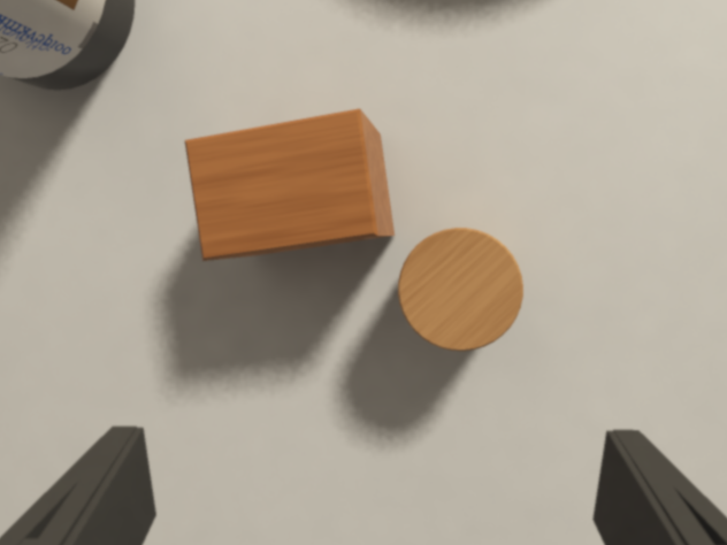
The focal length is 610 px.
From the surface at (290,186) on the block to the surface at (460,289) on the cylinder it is 4.6 cm.
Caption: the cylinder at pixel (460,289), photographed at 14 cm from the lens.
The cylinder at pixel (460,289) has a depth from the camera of 14 cm.
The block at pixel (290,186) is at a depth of 13.6 cm.
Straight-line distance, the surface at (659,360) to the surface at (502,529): 6.3 cm.
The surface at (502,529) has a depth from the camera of 17.1 cm.
